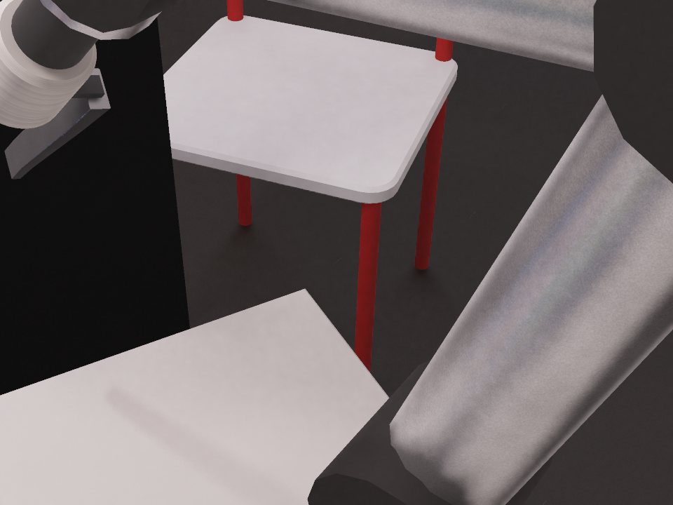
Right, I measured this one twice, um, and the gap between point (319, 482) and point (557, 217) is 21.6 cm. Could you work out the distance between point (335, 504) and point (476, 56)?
220.8 cm
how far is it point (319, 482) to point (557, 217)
21.6 cm
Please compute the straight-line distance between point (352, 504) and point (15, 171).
36.3 cm
